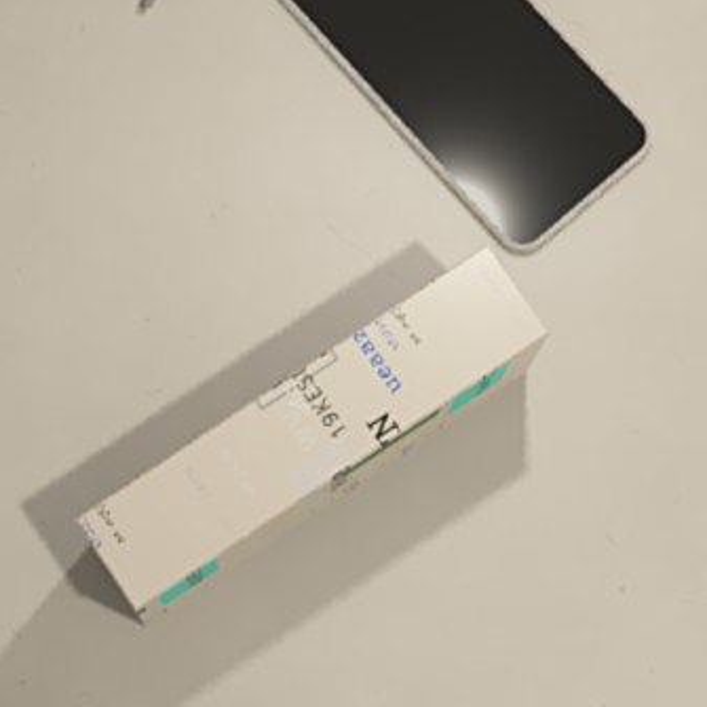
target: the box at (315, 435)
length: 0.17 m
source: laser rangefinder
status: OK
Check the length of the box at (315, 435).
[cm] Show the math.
Real size = 17.0 cm, as given
There's nothing to calculate: the length is 17.0 cm.
